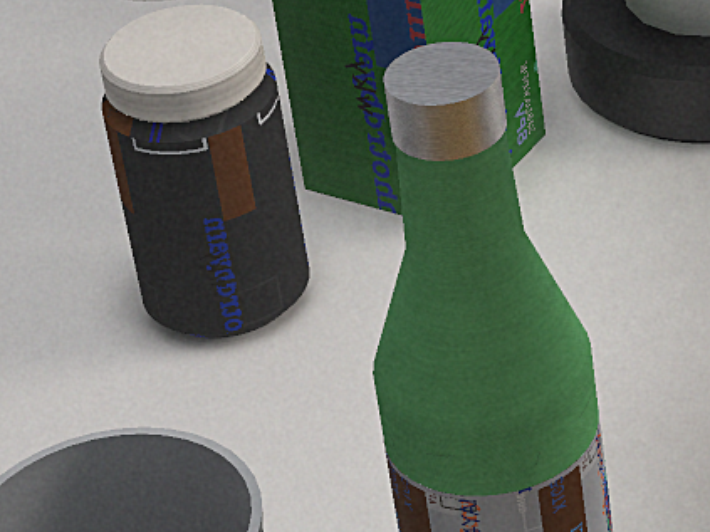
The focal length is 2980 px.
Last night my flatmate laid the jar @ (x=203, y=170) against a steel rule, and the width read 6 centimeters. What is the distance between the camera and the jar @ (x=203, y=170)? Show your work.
True span: about 6.0 cm (from the question)
Edges: (119, 188), (288, 154)
Apparent span = sqrt((288 - 119)^2 + (188 - 154)^2) = 172 px
Depth = focal length * true span / apparent span = 2980 * 6.0 / 172 = 104.0 cm
